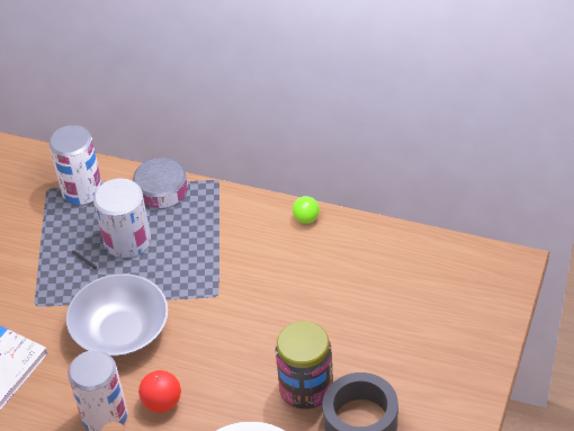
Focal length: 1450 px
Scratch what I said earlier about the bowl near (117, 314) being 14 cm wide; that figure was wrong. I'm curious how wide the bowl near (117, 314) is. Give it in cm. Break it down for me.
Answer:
Depth ≈ 214.0 cm
Edges: (66, 315), (167, 315)
Span in pixels = 167 − 66 = 101 px
True span = depth × span in pixels ÷ focal length = 214.0 × 101 ÷ 1450 = 14.9 cm
